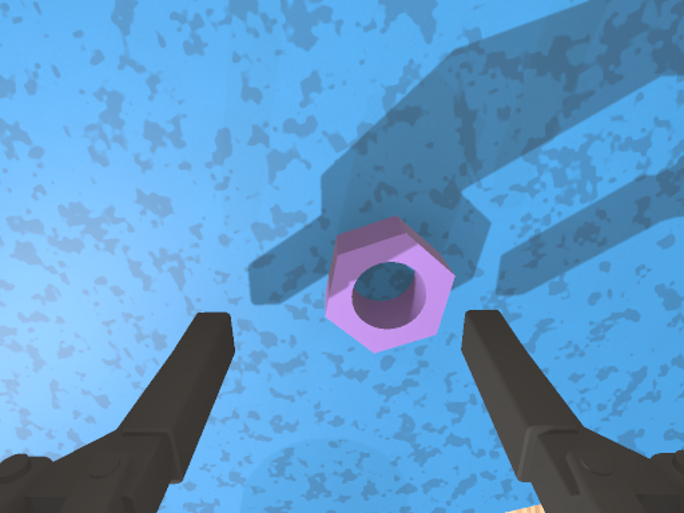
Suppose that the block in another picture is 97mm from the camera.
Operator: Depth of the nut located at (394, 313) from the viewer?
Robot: 125mm
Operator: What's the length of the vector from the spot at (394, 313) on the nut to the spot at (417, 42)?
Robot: 74mm
